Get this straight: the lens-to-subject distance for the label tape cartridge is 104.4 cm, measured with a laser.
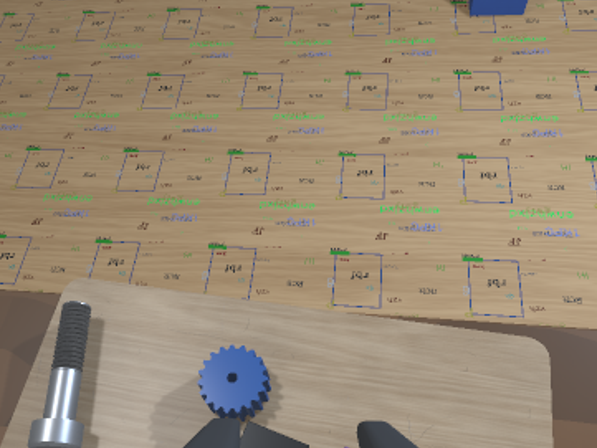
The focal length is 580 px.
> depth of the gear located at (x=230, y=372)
approximately 34.2 cm
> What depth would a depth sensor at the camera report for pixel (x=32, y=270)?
approximately 131.4 cm
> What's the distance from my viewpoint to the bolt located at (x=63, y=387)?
approximately 33.8 cm
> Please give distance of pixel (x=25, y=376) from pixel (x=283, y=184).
approximately 106.4 cm
